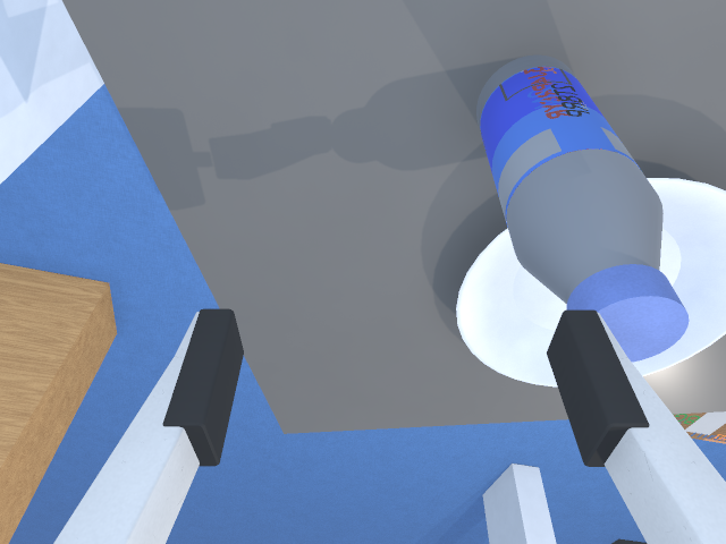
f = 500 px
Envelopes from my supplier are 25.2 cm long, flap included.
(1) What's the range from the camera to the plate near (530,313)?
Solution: The camera is separated from the plate near (530,313) by 35.7 cm.
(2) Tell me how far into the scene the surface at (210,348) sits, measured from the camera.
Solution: The z-distance from the camera to the surface at (210,348) is 12.8 cm.
